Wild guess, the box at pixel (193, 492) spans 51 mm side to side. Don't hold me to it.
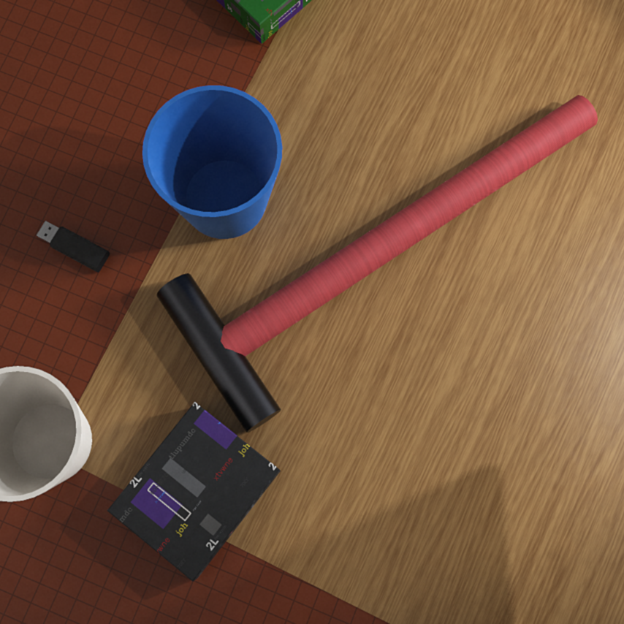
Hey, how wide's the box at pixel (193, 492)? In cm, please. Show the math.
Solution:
Distance: about 56.6 cm
Endpoints: (150, 546), (238, 437)
Size in the image = sqrt((238 - 150)^2 + (546 - 437)^2) = 140 px
Focal length: about 900 px
True size = distance * size in the image / focal length = 56.6 * 140 / 900 = 8.8 cm
